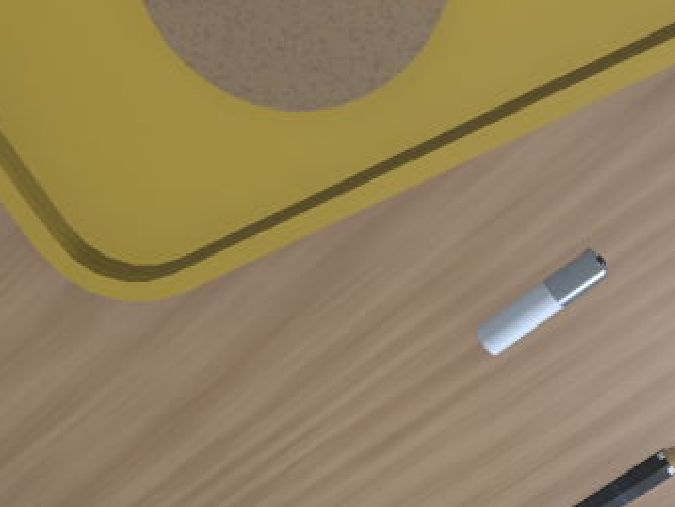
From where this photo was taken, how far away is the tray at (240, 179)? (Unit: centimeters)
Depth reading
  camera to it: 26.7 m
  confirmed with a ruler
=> About 26.7 cm, going by the photo. Is 26.7 m a typo?
